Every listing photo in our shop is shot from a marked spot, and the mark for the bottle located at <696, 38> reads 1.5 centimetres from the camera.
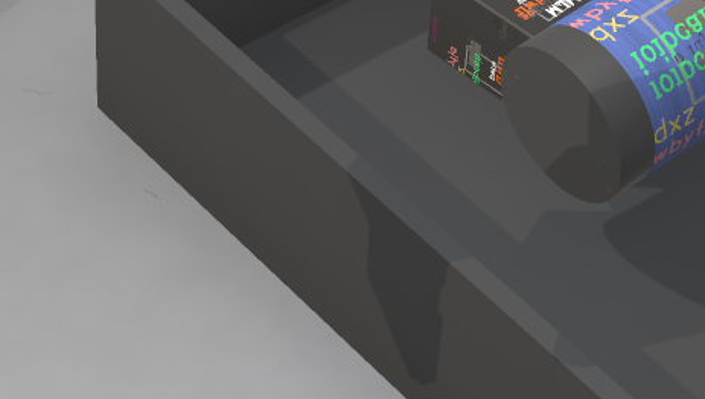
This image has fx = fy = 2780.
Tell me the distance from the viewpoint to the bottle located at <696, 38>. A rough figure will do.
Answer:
1.5 centimetres can't be right. It looks like about 89 centimetres.
